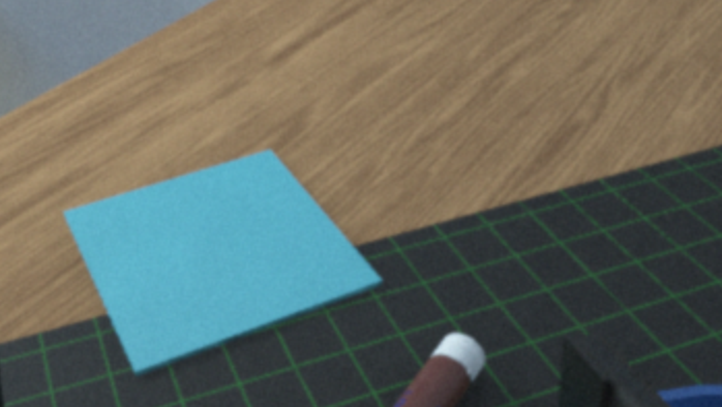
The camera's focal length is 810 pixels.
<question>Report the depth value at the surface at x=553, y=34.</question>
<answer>19.8 inches.</answer>
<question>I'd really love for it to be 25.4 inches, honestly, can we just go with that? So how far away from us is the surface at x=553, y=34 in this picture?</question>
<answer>19.8 inches.</answer>
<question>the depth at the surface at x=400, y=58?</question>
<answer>18.7 inches.</answer>
